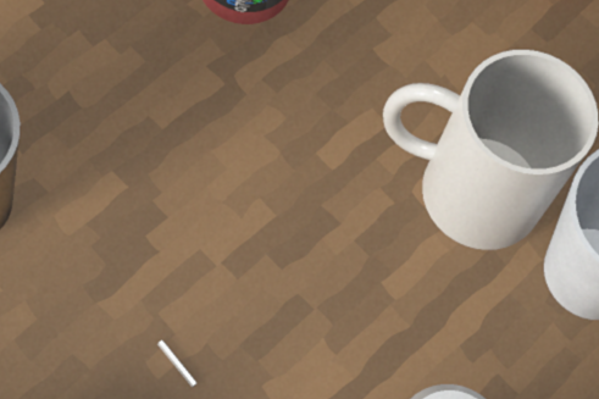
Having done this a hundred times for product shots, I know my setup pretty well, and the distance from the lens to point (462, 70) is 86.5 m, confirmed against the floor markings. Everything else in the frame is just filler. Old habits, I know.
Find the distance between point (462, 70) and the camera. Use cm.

That 86.5 m doesn't fit this picture. I'd estimate 86.5 cm.

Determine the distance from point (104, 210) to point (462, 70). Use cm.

About 24.3 cm.

